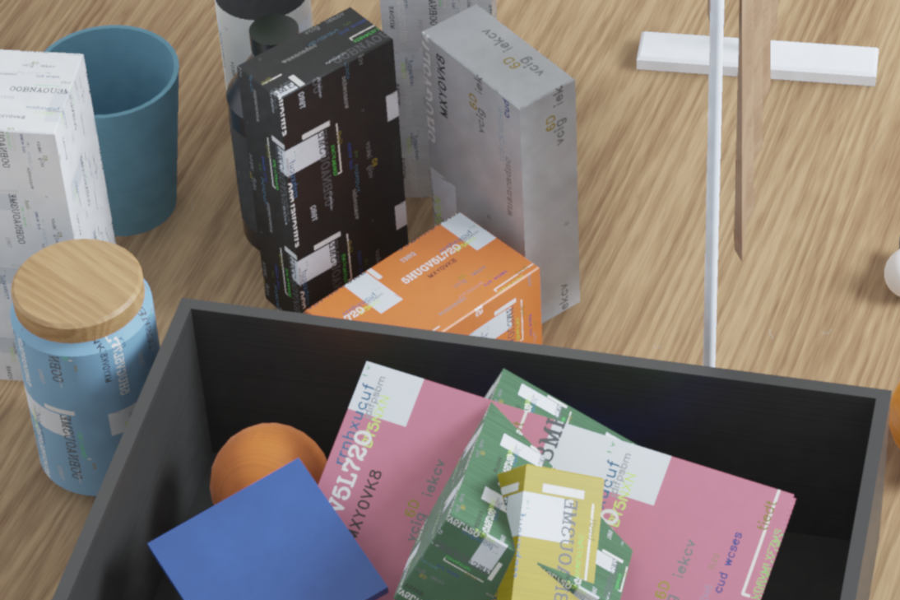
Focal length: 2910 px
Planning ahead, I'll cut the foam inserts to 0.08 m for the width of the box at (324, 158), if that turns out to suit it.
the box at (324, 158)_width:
0.09 m
